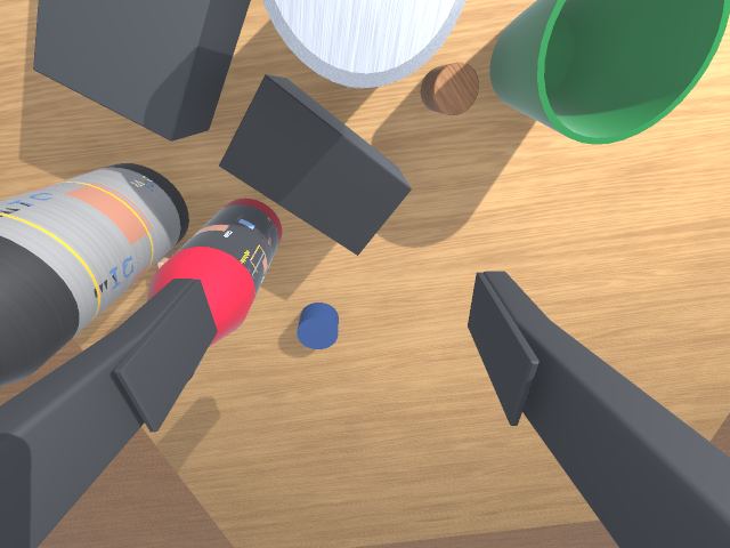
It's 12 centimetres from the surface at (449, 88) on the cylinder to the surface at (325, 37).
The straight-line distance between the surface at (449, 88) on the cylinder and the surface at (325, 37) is 12 centimetres.
